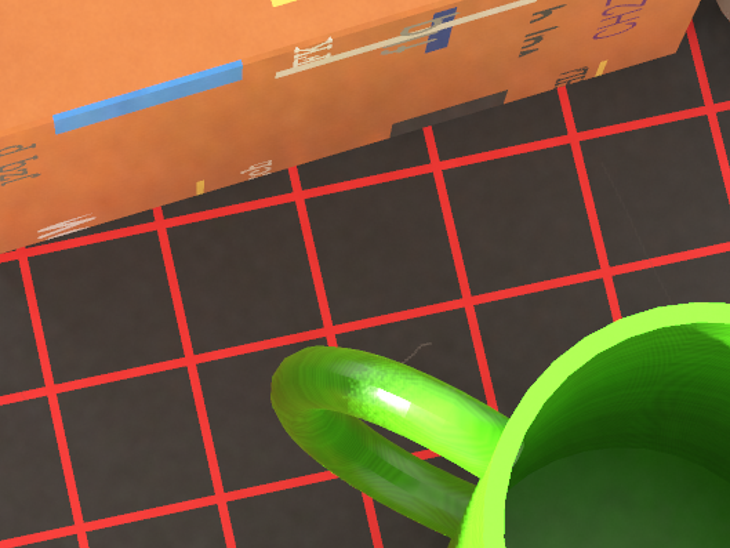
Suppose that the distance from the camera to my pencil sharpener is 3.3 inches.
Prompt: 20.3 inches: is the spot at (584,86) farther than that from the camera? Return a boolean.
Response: True

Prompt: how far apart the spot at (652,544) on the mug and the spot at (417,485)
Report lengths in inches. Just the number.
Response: 2

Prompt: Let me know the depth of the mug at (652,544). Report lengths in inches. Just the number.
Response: 25.7

